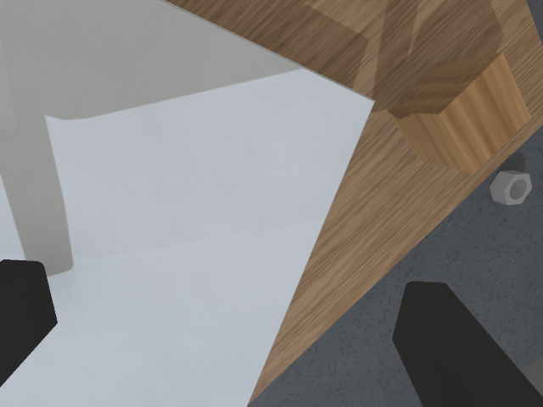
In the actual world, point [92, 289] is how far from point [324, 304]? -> 105 mm
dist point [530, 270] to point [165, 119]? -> 227 mm
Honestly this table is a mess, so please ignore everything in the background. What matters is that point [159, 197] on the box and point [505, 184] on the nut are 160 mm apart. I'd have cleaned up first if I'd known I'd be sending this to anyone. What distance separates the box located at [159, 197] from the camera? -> 98 mm
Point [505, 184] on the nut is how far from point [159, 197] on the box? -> 160 mm
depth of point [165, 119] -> 92 mm
